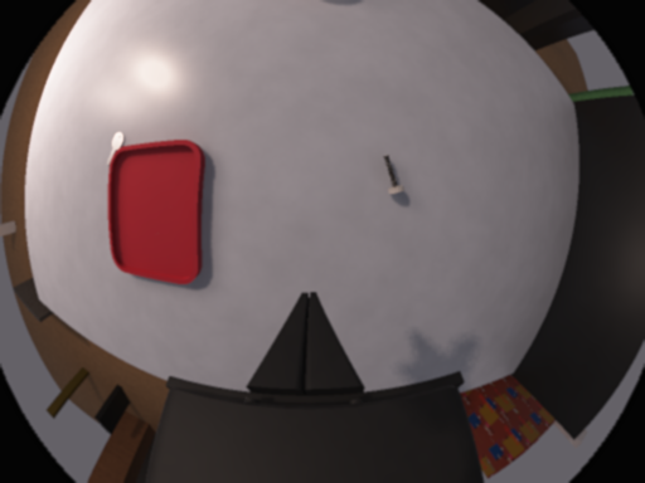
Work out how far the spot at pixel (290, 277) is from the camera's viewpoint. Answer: around 0.261 m
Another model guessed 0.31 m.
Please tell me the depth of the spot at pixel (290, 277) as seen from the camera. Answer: around 0.261 m
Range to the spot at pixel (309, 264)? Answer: around 0.26 m
